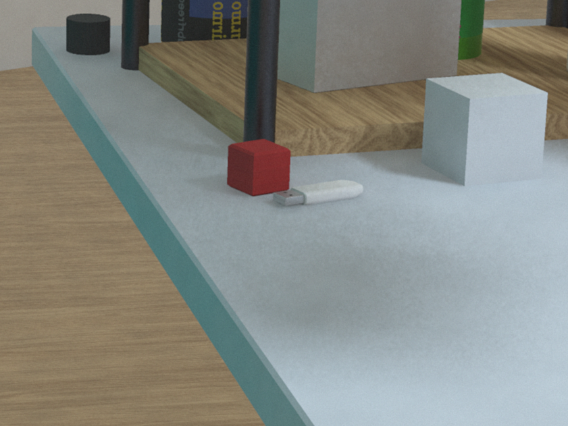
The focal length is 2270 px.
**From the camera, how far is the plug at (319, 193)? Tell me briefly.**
Relative to the camera, the plug at (319, 193) sits at a depth of 48 inches.

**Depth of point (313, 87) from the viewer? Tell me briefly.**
Measured from the camera, point (313, 87) is 54.9 inches away.

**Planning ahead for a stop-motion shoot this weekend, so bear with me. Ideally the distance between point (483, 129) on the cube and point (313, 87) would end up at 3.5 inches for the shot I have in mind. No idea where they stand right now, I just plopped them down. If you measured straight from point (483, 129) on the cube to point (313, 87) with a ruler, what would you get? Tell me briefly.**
Point (483, 129) on the cube and point (313, 87) are 6.5 inches apart.

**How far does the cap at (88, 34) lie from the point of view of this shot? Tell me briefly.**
The camera sees the cap at (88, 34) at a depth of 60.7 inches.

